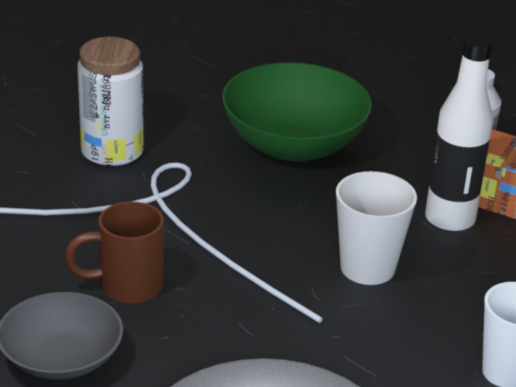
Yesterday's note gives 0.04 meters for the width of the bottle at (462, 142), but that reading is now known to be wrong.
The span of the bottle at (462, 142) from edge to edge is 0.06 meters.
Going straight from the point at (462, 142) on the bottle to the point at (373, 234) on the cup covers 0.16 meters.
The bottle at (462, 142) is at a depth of 1.47 meters.
